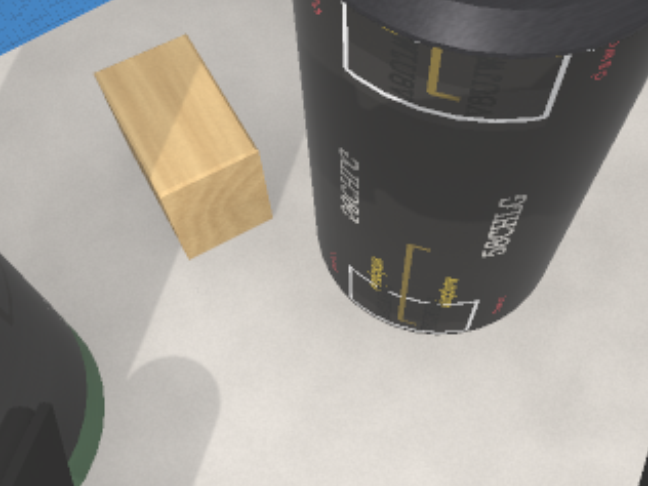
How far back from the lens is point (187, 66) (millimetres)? 206
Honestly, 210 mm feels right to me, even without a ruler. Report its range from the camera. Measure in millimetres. 206
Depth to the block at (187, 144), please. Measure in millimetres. 196
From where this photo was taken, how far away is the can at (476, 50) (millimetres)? 104
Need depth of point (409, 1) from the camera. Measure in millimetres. 105
